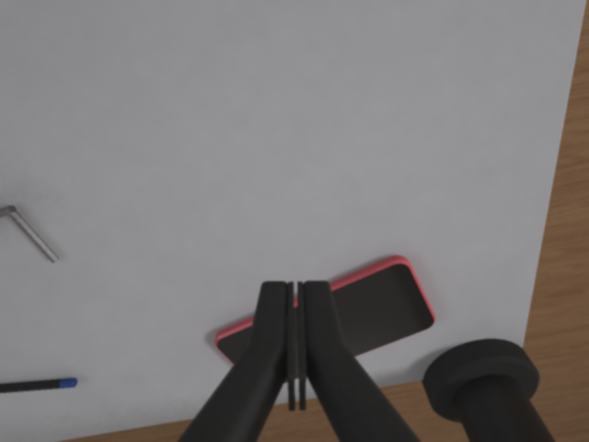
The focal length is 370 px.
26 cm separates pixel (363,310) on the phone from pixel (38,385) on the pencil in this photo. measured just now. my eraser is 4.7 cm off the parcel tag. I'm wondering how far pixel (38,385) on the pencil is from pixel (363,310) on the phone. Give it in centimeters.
26 cm
